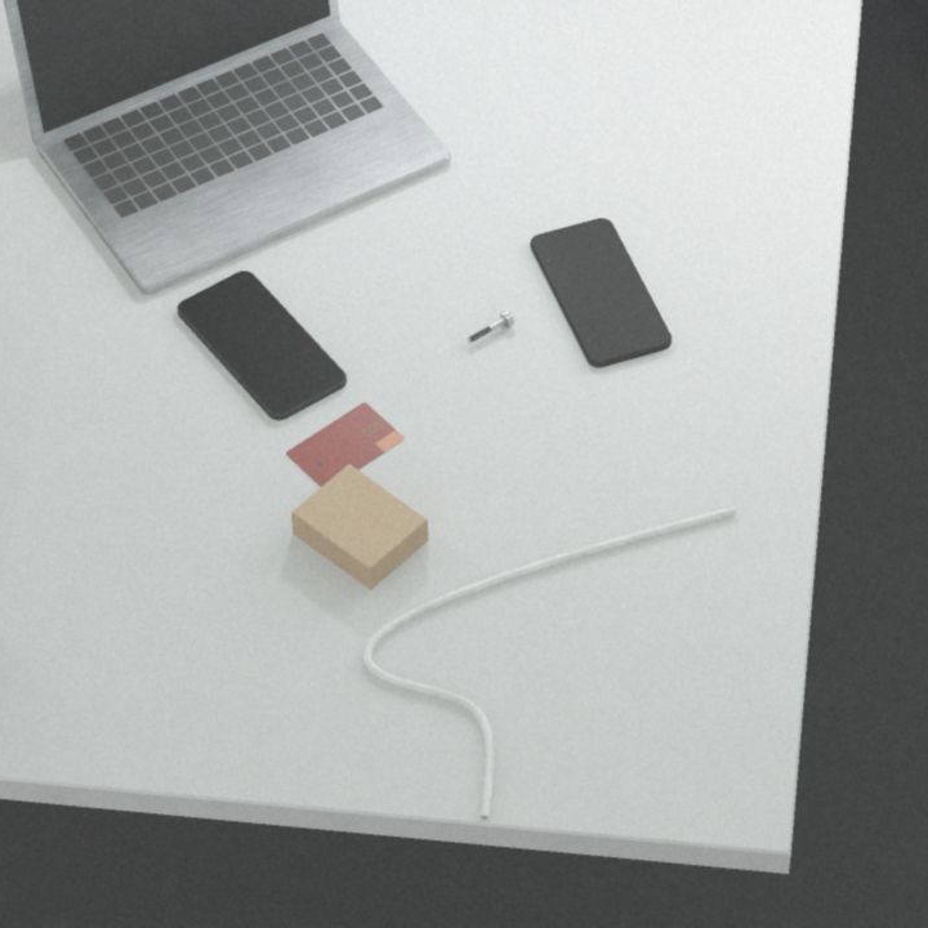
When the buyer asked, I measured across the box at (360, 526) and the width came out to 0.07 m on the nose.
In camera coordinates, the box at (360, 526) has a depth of 2.12 m.
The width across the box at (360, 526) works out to 0.07 m.
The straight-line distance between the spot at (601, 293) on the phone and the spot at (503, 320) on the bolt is 0.07 m.
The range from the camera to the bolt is 2.25 m.
